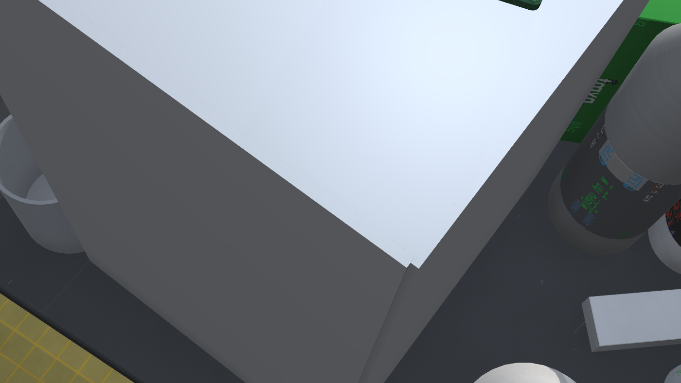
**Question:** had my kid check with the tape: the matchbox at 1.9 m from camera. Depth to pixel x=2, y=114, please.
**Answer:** 0.834 m.

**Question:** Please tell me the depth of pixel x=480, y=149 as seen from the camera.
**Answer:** 0.347 m.

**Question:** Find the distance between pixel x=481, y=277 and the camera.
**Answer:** 0.806 m.

